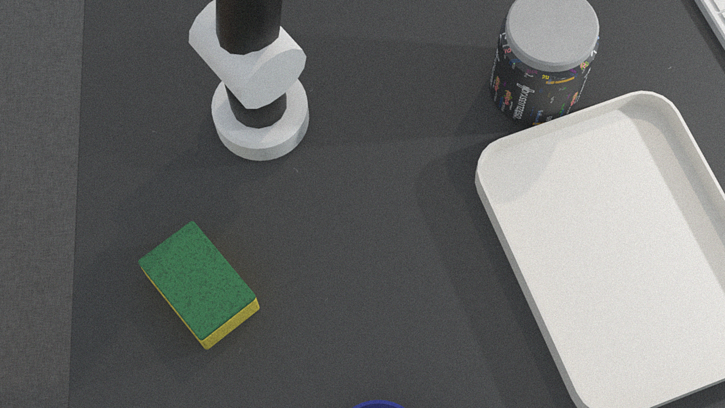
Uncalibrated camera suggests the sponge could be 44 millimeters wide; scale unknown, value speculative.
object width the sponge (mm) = 62
